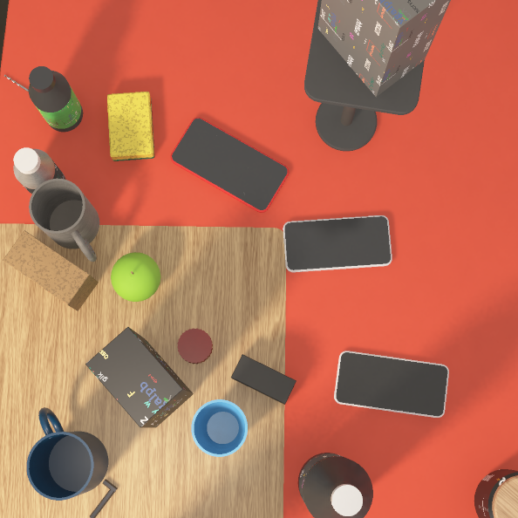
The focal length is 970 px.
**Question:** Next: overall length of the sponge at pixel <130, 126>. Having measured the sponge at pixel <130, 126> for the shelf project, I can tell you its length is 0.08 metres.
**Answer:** 0.08 metres

